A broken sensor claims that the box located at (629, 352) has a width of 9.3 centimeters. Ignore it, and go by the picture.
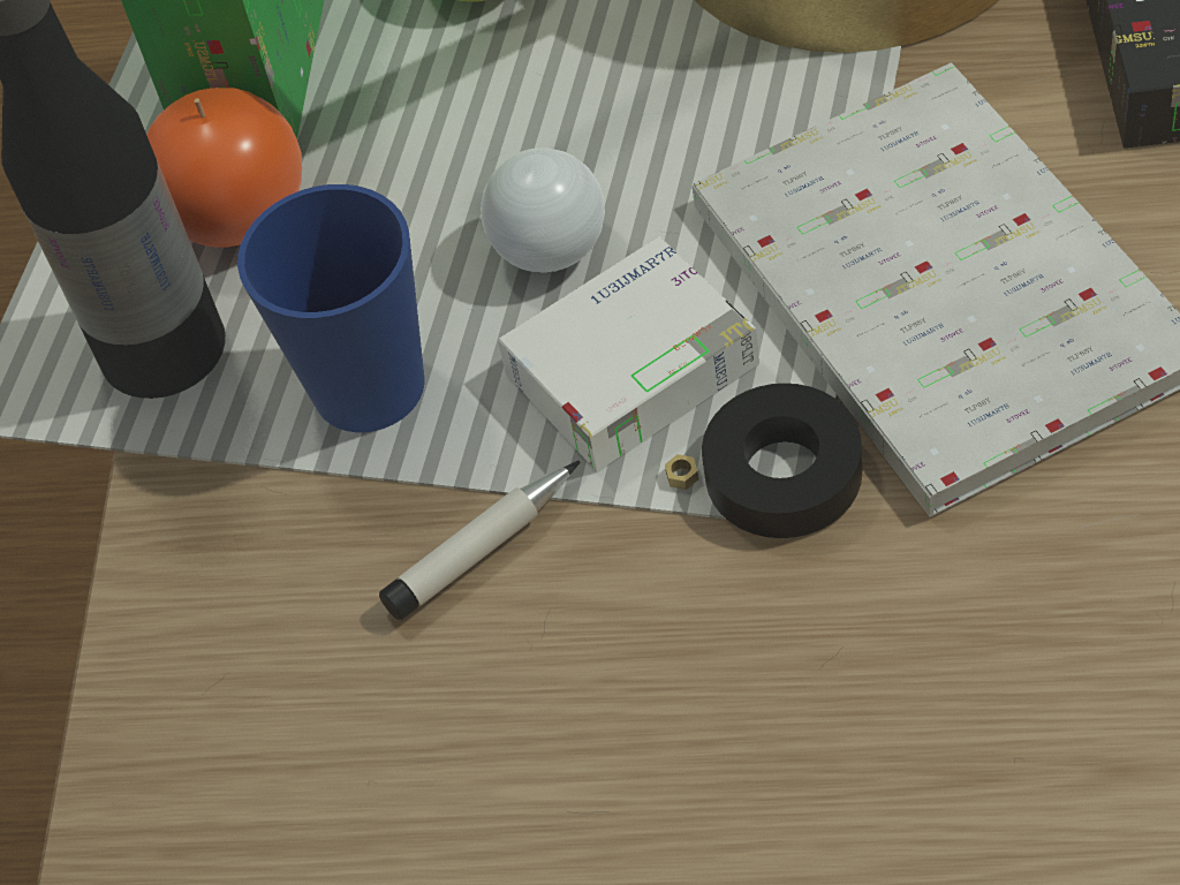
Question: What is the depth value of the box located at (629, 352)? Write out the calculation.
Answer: Real span ~ 9.4 cm
Opposite edges: (541, 409), (717, 292)
Apparent span = sqrt((717 - 541)**2 + (409 - 292)**2) = 211 px
Focal length ~ 2240 px
Distance from the camera = focal length * real span / apparent span = 2240 * 9.4 / 211 = 99.8 cm
